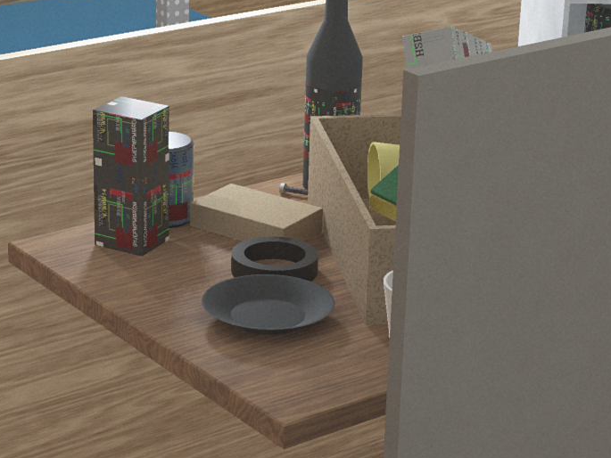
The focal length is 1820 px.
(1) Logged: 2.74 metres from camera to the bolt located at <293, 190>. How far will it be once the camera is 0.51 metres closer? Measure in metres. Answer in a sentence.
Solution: It works out to 2.23 metres.
